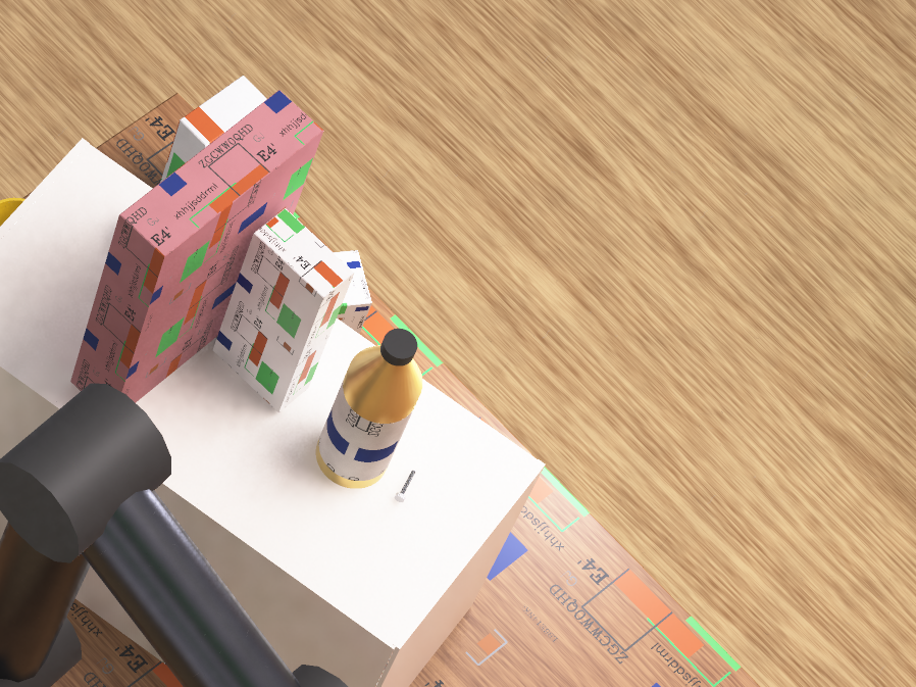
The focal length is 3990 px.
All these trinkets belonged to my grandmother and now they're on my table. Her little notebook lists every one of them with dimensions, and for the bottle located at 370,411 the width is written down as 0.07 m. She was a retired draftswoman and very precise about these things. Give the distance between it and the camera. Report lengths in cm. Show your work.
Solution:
True span = 7.0 cm (as stated)
Edge pixels: (337, 392), (407, 422)
Span in the image = sqrt((407 - 337)^2 + (422 - 392)^2) = 76 px
Depth = focal length * true span / span in the image = 3990 * 7.0 / 76 = 367.5 cm
